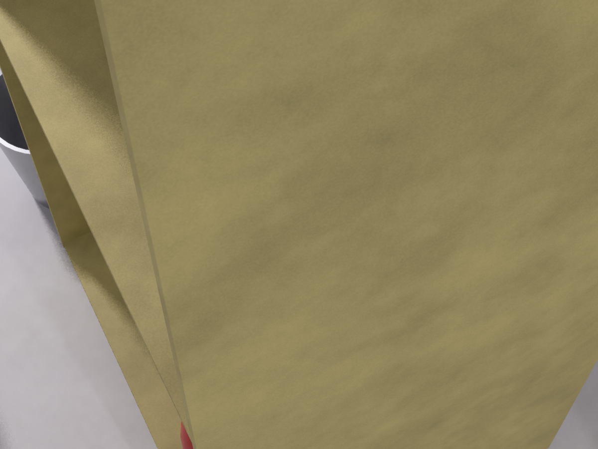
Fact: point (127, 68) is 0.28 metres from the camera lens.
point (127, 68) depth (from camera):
0.28 metres
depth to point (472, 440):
0.72 metres
